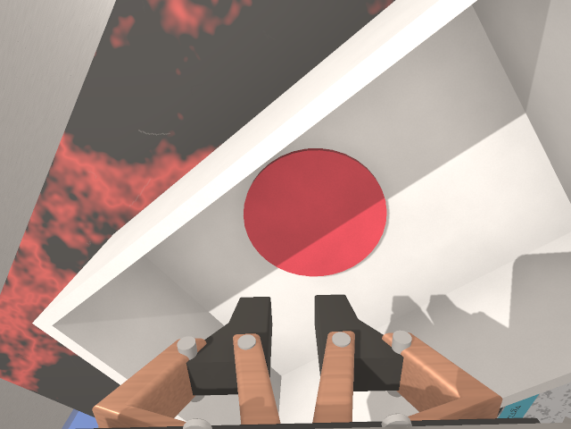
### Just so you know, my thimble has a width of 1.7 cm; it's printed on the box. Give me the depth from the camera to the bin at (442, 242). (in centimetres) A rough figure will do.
23 cm

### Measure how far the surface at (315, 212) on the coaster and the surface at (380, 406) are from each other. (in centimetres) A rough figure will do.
12 cm

